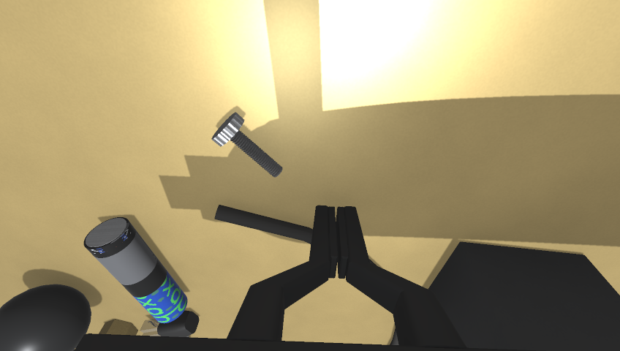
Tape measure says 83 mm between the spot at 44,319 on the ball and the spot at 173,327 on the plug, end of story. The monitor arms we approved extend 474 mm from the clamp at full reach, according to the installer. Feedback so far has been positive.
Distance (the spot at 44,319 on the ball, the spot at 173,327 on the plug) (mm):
83
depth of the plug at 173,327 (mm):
231
